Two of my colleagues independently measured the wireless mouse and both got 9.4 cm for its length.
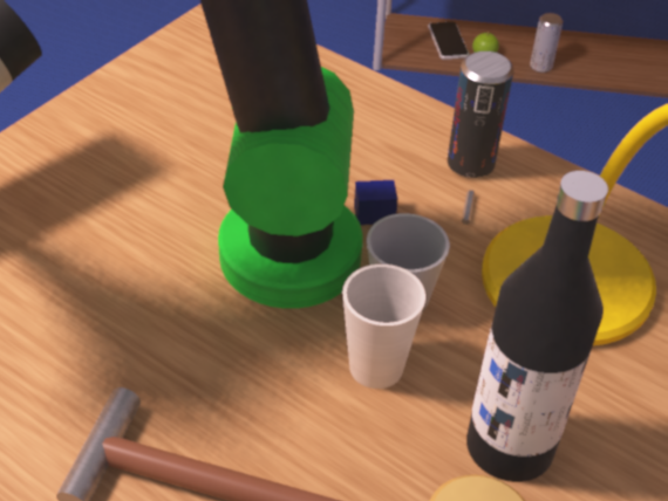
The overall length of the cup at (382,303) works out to 11.3 cm.
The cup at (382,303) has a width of 6 cm.
